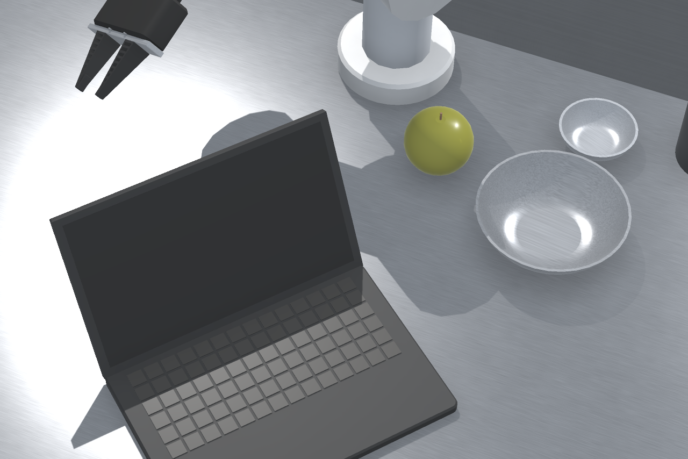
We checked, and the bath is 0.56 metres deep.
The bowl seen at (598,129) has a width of 0.09 metres.
